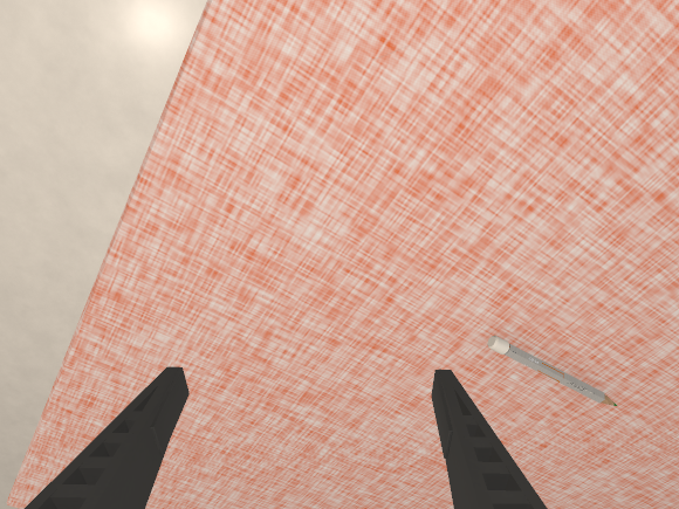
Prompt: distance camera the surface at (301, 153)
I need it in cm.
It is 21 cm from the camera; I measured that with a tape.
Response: 21 cm

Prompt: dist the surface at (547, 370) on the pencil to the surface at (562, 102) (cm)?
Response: 16.9 cm

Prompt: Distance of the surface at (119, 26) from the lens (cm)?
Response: 84.6 cm

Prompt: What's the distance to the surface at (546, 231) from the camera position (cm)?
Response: 23 cm

